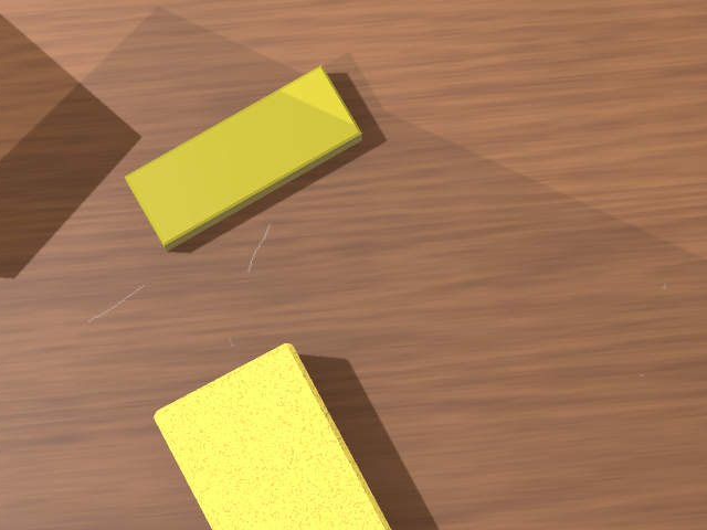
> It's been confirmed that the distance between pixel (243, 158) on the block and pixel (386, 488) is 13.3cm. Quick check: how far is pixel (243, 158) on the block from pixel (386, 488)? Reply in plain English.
You said it's 13.3cm.
